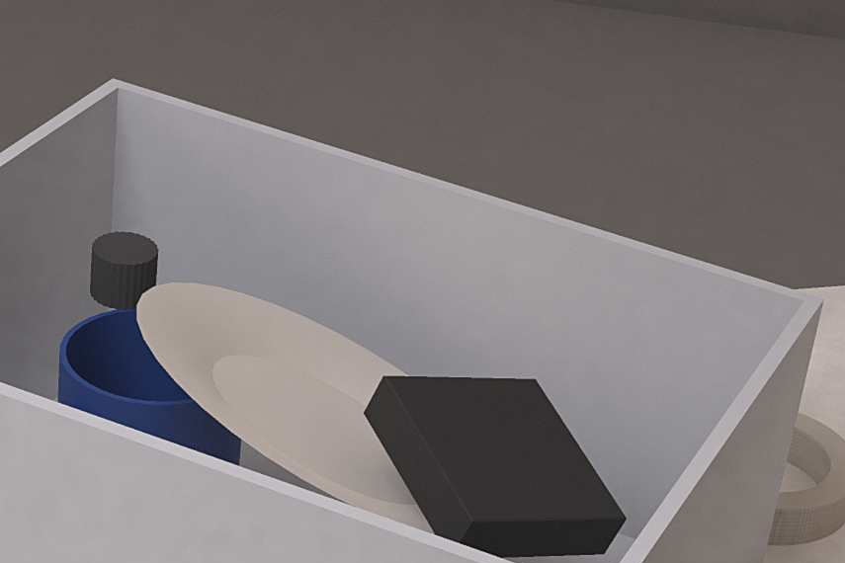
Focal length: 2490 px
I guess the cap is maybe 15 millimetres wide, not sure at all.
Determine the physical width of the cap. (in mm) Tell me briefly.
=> Roughly 32 mm.
